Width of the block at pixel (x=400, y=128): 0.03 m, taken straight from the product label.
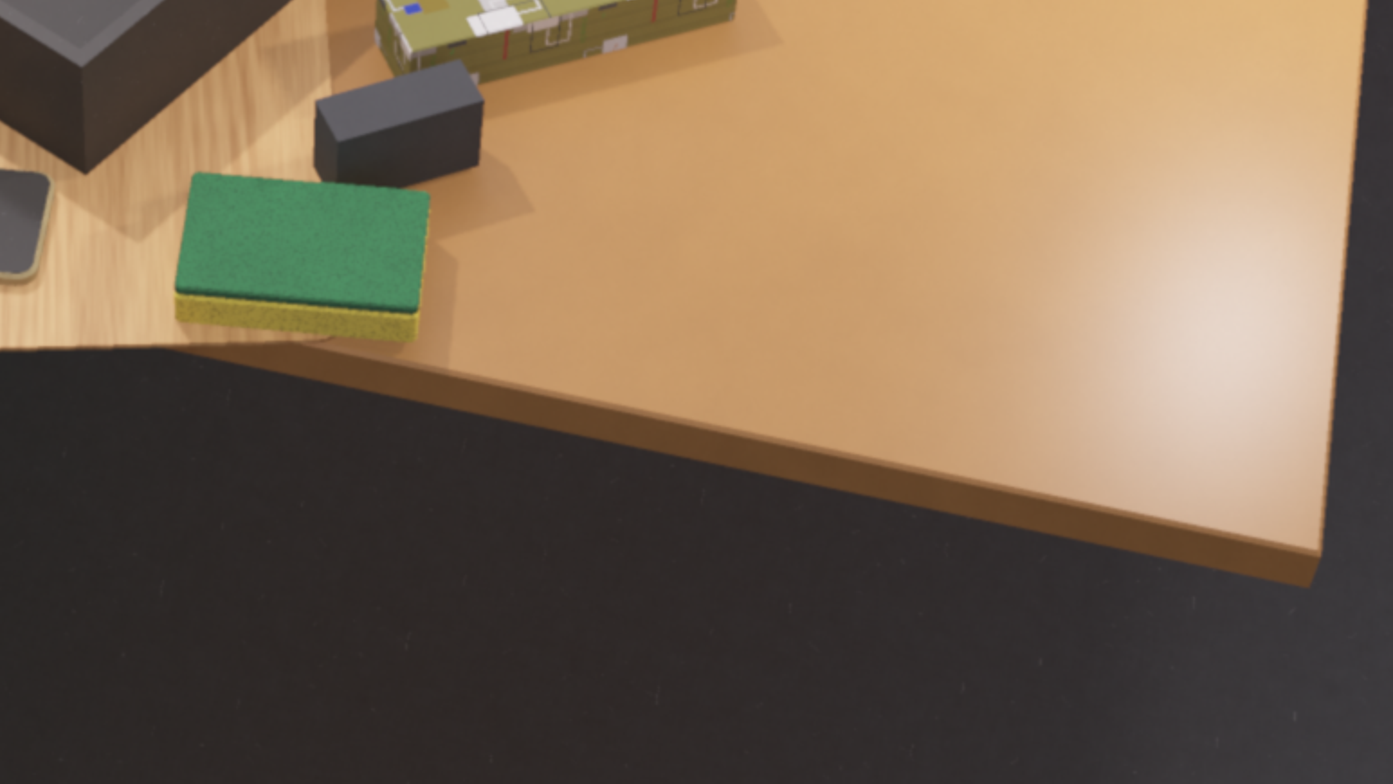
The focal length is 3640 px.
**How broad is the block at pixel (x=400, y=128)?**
0.03 m

